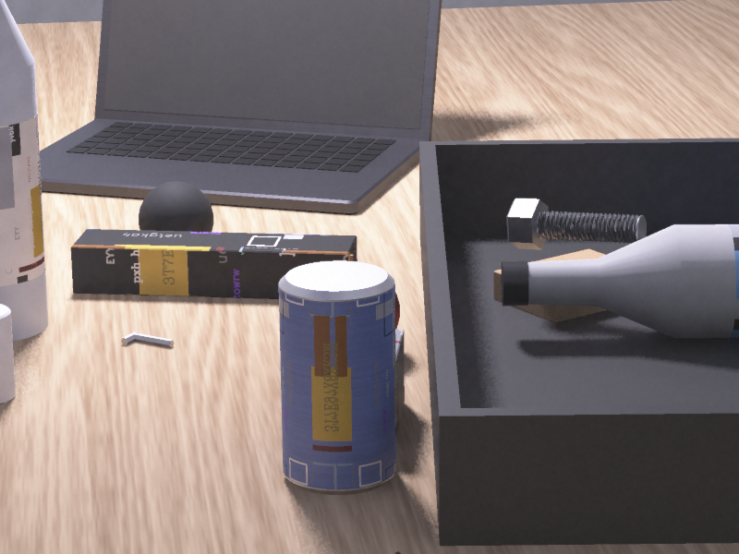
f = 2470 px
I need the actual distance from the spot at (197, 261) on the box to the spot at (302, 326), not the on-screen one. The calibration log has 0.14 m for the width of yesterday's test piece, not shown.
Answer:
0.39 m
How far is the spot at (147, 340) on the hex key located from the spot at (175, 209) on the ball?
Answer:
0.19 m
